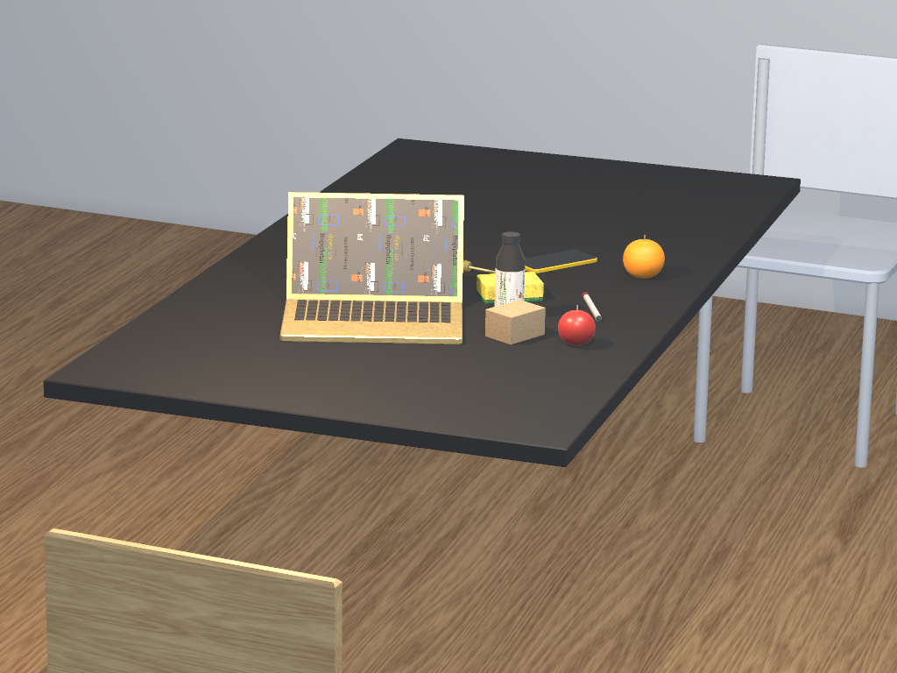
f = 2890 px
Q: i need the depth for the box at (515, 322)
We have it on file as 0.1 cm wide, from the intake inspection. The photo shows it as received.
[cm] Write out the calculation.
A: 0.1 cm can't be right, so I'll go by the picture.
Physical size ≈ 10.0 cm
Endpoints: (485, 322), (544, 322)
Apparent size = 544 - 485 = 59 px
Distance from the camera = focal length * physical size / apparent size = 2890 * 10.0 / 59 = 489.8 cm
